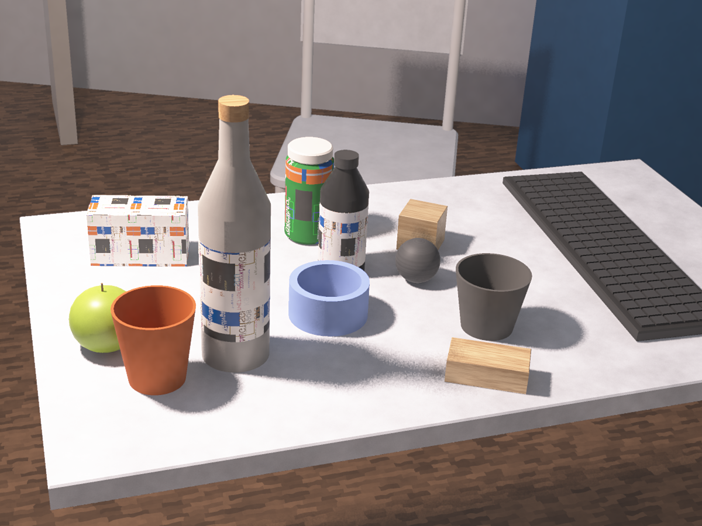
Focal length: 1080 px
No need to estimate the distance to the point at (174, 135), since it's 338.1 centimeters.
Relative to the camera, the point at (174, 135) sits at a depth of 338.1 centimeters.
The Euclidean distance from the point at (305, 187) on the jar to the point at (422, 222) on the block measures 13.8 centimeters.
